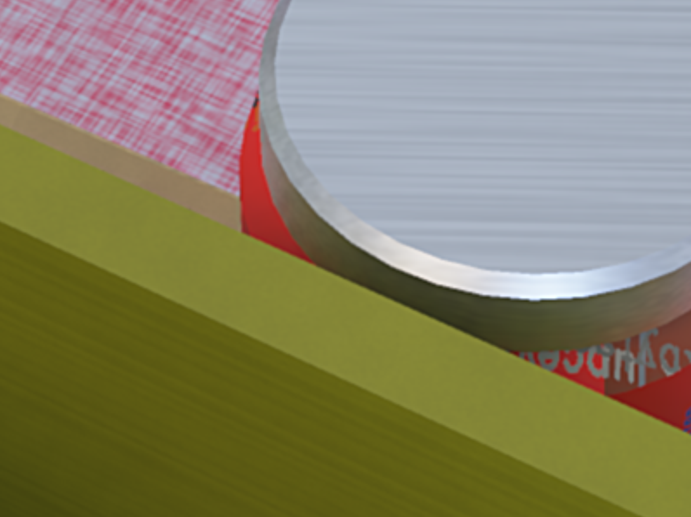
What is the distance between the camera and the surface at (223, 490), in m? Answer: about 0.355 m
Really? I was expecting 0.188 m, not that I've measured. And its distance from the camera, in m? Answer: about 0.355 m
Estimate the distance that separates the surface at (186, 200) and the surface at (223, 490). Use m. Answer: about 0.136 m
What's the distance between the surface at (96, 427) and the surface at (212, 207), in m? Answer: about 0.128 m
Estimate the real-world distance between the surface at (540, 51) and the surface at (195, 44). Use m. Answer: about 1.263 m
